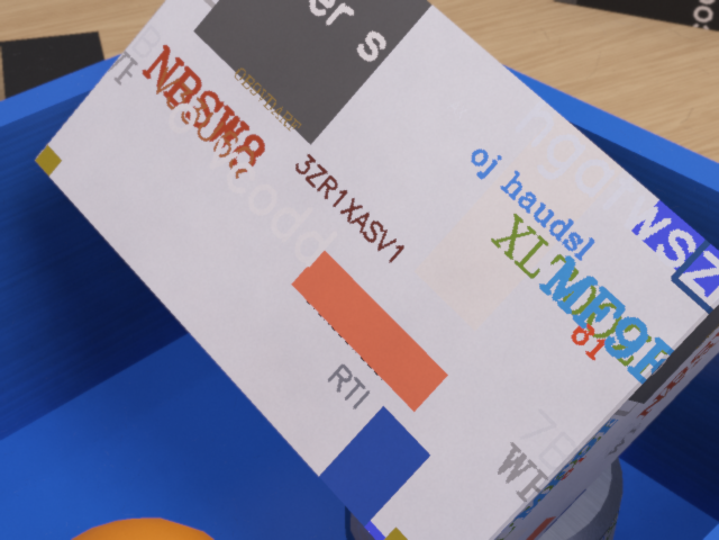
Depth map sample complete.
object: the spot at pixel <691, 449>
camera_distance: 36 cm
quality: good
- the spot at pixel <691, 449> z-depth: 36 cm
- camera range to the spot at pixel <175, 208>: 30 cm
